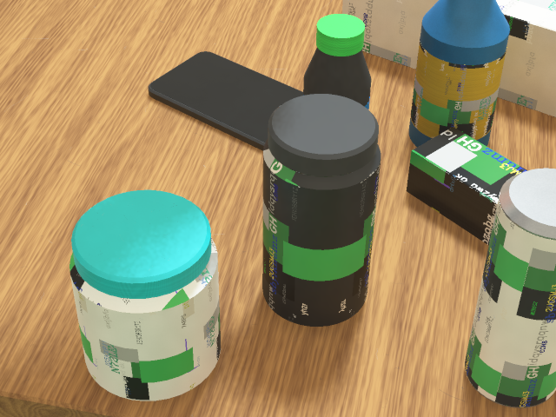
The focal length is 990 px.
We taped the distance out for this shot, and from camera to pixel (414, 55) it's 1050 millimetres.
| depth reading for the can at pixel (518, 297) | 645 millimetres |
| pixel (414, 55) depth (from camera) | 1050 millimetres |
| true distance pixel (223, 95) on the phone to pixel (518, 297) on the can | 447 millimetres |
